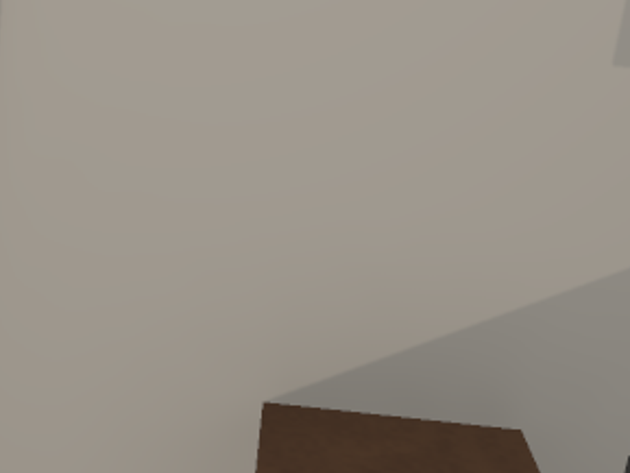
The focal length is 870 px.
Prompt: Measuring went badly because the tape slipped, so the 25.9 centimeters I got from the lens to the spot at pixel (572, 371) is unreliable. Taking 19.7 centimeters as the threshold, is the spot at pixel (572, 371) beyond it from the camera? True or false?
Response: False.

